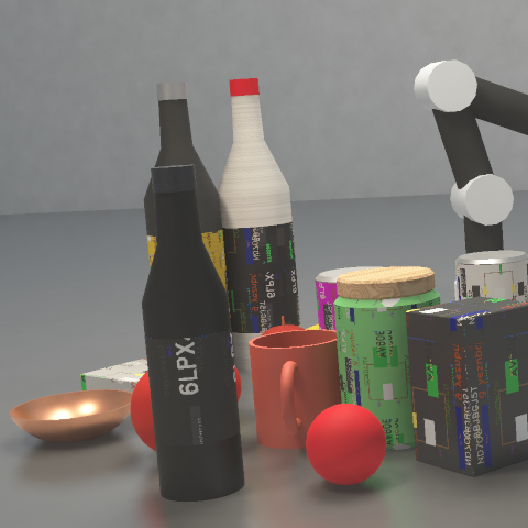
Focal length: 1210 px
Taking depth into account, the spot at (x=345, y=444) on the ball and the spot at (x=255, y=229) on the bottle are 0.457 metres apart.
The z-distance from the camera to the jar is 0.915 metres.
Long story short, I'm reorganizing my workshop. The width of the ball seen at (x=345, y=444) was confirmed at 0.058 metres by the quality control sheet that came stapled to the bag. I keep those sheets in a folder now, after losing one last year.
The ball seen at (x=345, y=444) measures 0.058 metres across.
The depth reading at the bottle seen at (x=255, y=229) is 1.31 metres.
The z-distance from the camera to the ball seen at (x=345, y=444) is 0.873 metres.
